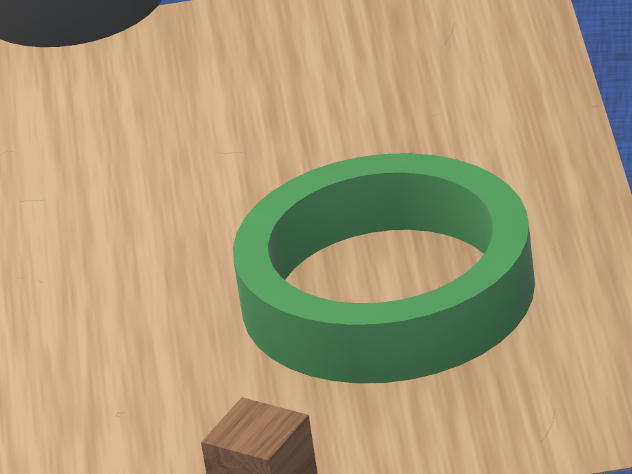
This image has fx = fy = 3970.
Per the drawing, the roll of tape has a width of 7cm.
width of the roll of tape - 7cm
